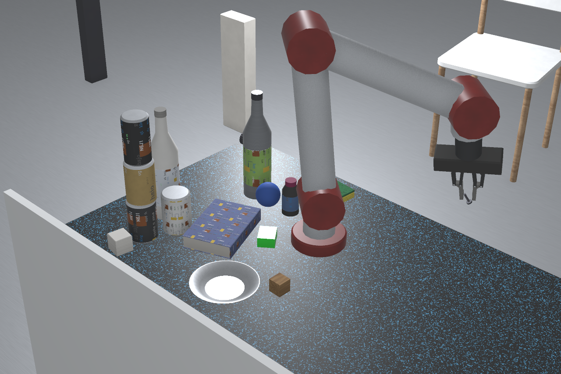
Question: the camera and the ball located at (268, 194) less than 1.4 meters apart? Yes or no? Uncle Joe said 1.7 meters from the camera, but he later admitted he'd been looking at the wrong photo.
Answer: No.

